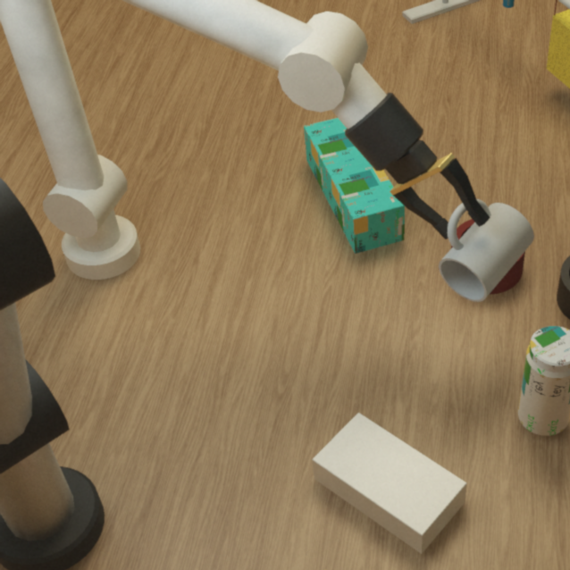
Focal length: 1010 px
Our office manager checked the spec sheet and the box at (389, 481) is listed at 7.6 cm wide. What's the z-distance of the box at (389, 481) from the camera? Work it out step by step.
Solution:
Physical size = 7.6 cm (your figure)
Edges: (365, 514), (411, 447)
Size in the image = √((411 − 365)² + (514 − 447)²) = 81 px
Distance from the camera = focal length × physical size ÷ size in the image = 1010 × 7.6 ÷ 81 = 94.8 cm
